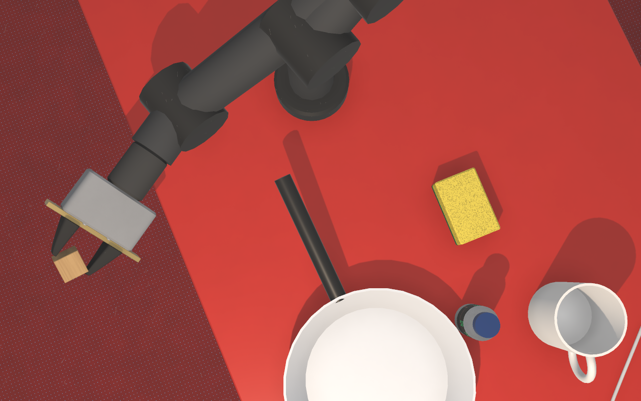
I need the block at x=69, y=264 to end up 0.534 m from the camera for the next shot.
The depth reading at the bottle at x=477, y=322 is 0.784 m.
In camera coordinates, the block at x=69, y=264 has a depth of 0.784 m.
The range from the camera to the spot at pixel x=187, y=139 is 0.803 m.
